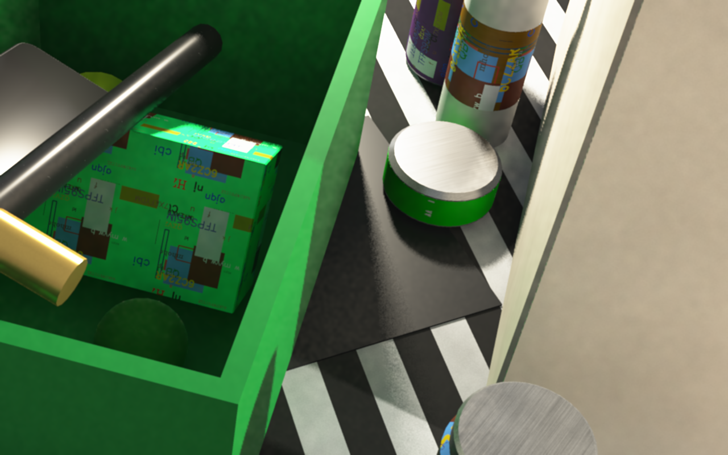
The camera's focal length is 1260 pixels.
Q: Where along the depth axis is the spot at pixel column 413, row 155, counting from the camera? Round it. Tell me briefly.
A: Roughly 0.91 m from the viewpoint.
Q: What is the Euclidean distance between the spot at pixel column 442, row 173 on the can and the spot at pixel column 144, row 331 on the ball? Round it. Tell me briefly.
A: About 0.27 m, straight-line.
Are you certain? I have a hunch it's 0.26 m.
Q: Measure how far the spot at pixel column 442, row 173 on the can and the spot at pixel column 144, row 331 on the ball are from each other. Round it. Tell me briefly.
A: Close to 0.27 m.
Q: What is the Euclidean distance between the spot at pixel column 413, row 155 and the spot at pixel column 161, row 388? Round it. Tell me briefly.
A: Estimated: 0.38 m.
